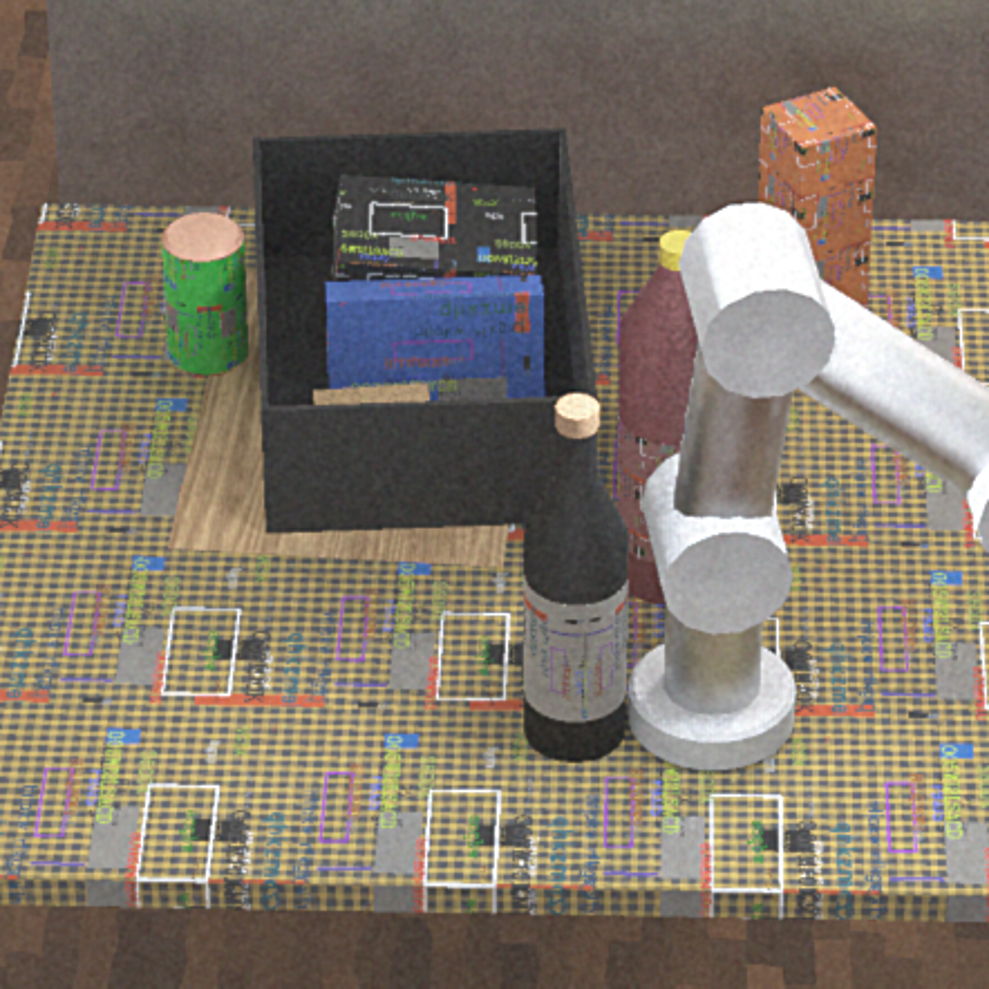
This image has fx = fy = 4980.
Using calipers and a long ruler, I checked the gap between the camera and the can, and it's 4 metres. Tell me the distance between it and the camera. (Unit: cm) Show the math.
Depth ≈ 400.0 cm (from the question)
Answer: 400.0 cm
